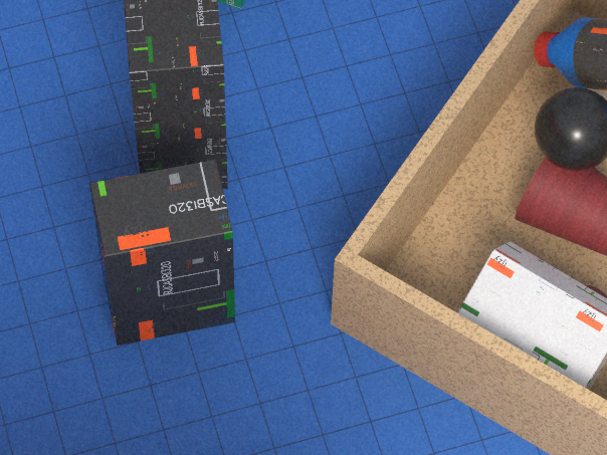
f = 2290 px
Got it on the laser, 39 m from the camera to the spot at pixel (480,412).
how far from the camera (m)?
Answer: 39 m can't be right. It looks like about 1.82 m.
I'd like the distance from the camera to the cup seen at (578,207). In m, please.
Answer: Around 1.84 m.
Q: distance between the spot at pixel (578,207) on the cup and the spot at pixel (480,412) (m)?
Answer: Around 0.18 m.
